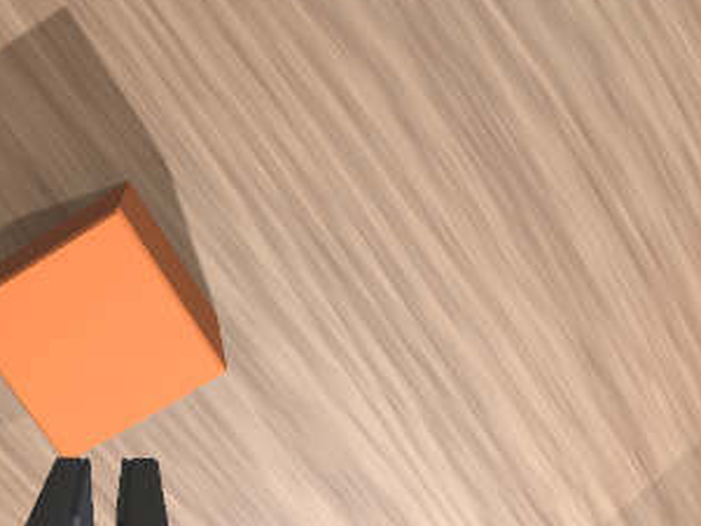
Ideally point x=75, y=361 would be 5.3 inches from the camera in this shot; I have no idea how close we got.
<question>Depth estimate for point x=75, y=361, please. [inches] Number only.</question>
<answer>7.3</answer>
